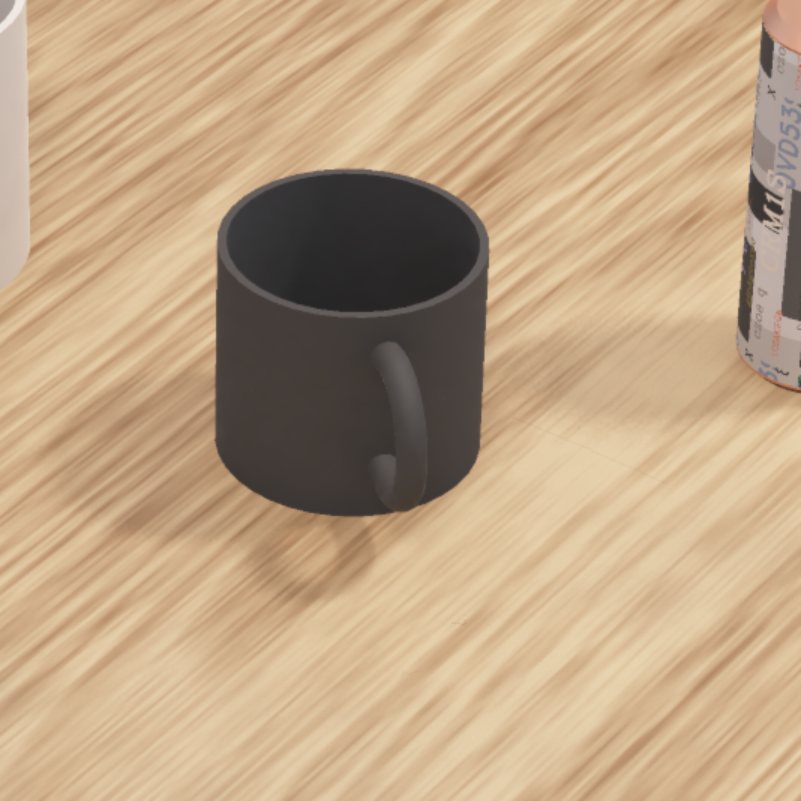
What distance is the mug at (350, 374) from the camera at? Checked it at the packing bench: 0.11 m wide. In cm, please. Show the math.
True span = 11.0 cm (from the question)
Edge pixels: (217, 341), (484, 344)
Span in pixels = sqrt((484 - 217)^2 + (344 - 341)^2) = 267 px
Focal length ≈ 4620 px
Depth = focal length * true span / span in pixels = 4620 * 11.0 / 267 = 190.3 cm
